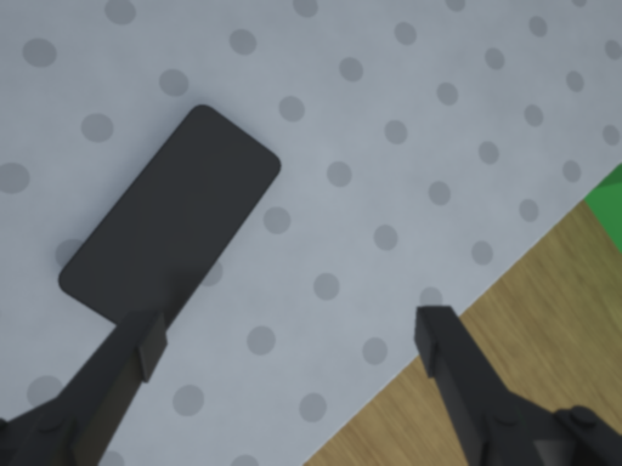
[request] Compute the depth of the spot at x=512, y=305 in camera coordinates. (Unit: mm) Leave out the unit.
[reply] 1237
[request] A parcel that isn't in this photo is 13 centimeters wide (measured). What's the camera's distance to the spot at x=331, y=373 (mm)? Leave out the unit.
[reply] 306
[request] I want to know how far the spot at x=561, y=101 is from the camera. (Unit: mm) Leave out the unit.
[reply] 384
